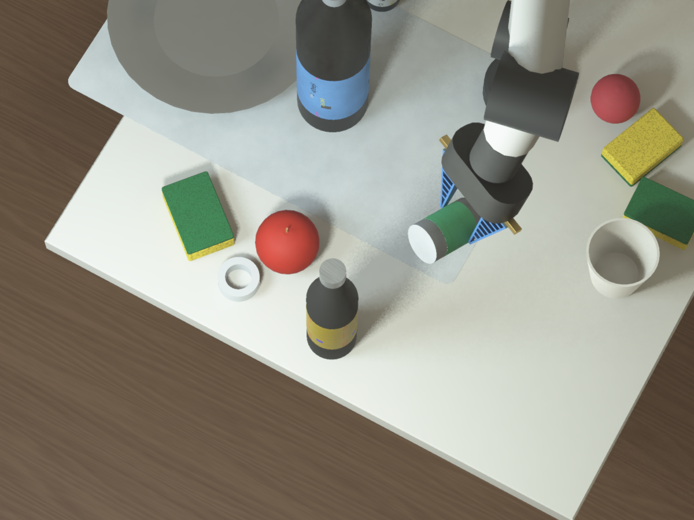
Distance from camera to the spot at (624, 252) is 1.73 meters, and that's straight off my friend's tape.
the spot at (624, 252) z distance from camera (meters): 1.73
